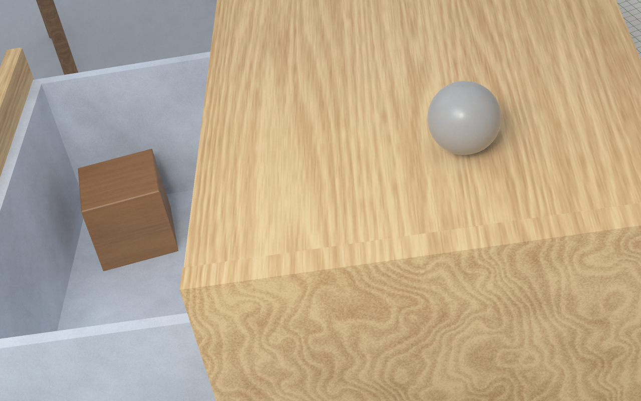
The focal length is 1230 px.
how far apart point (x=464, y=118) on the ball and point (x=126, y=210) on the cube 12.9 in.
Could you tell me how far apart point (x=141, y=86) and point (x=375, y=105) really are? 10 in.
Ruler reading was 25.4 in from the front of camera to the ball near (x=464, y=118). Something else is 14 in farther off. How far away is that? 39.4 in.
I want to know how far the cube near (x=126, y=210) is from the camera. 34.9 in.
